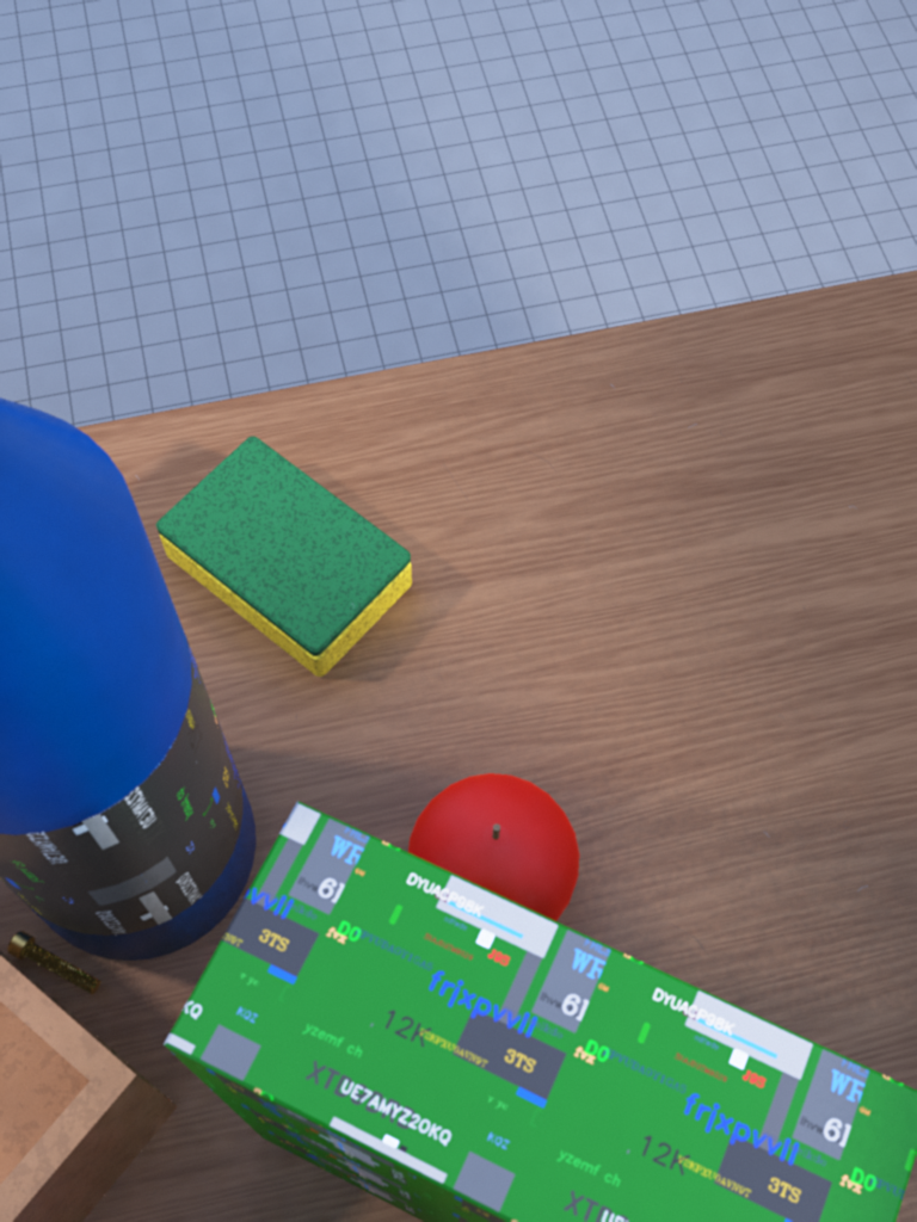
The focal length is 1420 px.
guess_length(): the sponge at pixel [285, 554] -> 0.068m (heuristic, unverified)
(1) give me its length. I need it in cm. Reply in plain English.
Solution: Around 9.2 cm long.
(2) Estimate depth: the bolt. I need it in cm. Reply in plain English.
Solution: About 51.6 cm.
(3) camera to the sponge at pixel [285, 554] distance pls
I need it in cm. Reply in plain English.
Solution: 56.8 cm from the camera.
